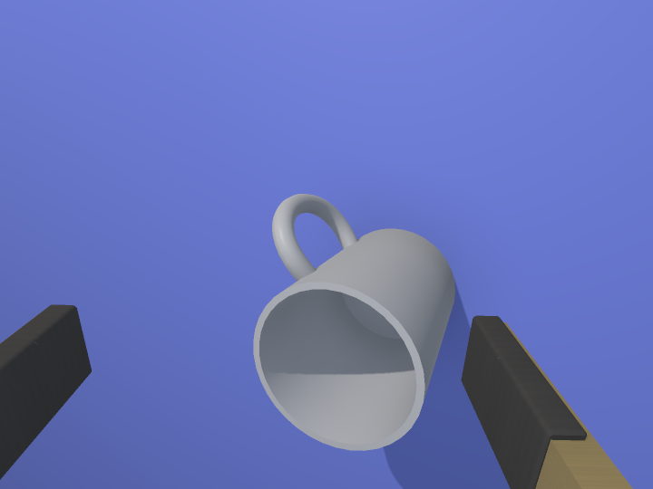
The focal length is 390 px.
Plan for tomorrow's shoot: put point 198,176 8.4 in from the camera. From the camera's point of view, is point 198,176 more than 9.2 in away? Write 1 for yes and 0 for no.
1
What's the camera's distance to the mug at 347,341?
9.2 in
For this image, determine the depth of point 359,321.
10.1 in
